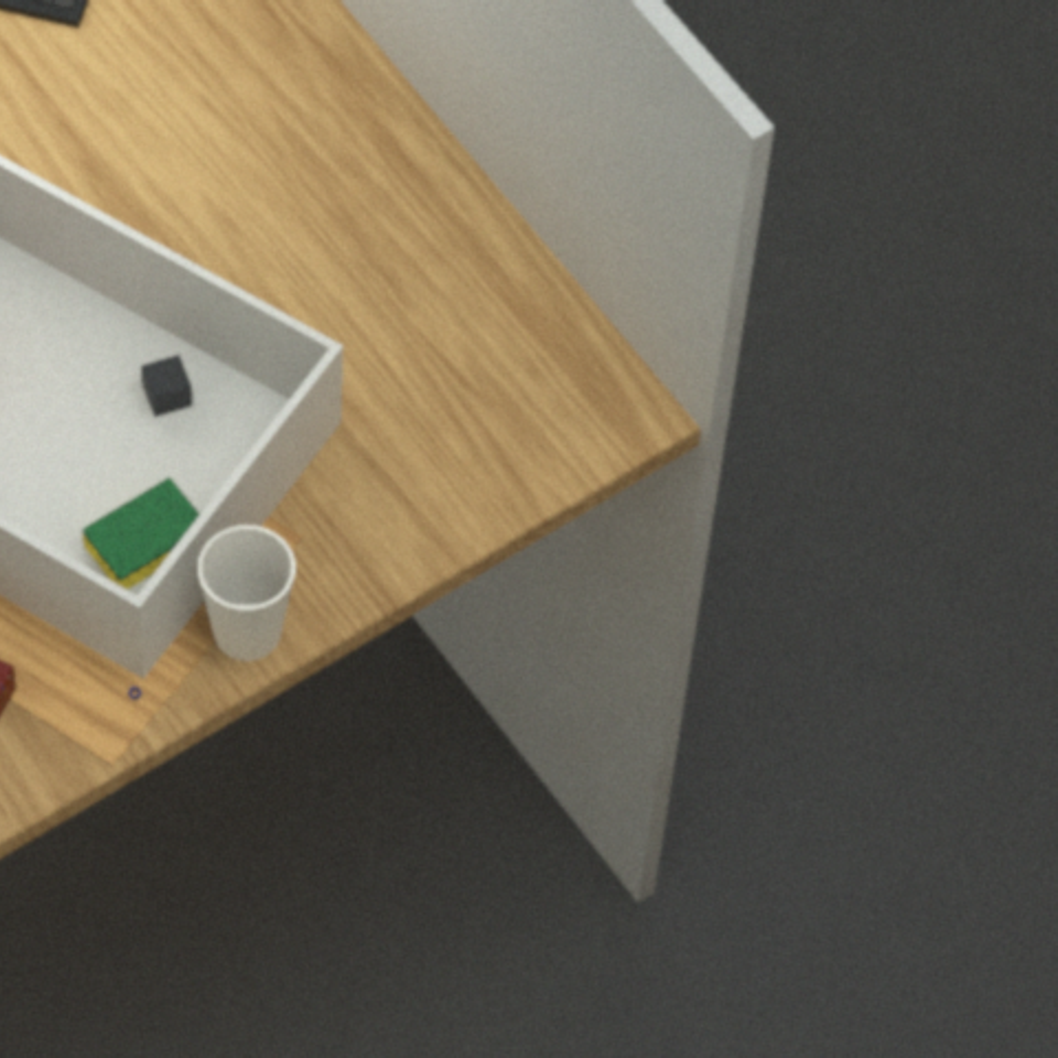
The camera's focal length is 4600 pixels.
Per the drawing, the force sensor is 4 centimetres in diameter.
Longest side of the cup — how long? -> About 12 centimetres.
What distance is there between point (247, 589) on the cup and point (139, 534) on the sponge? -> About 10 centimetres.
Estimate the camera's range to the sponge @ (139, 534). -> About 384 centimetres.
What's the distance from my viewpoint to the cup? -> About 382 centimetres.
